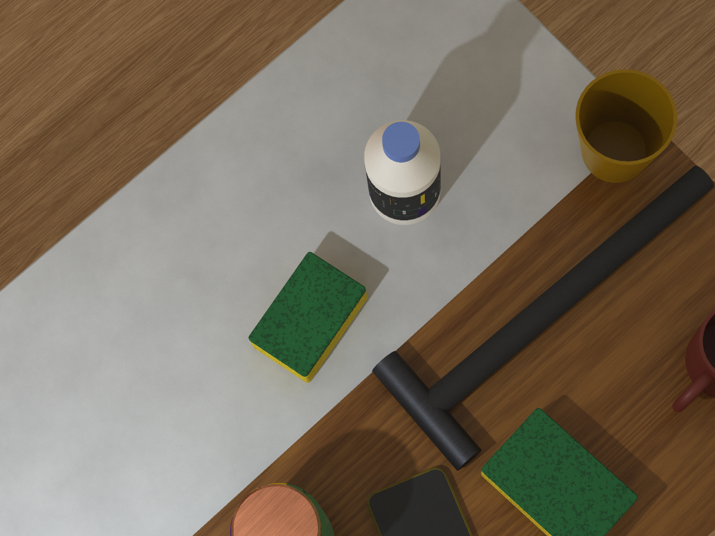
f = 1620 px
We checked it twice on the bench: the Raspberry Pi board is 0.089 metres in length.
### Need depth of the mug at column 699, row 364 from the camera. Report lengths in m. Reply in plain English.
The mug at column 699, row 364 sits about 1.31 metres away.

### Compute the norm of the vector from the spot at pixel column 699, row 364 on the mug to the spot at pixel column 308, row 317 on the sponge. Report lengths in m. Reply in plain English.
My estimate is 0.32 metres.

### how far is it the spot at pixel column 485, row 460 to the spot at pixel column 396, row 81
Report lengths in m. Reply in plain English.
roughly 0.35 metres

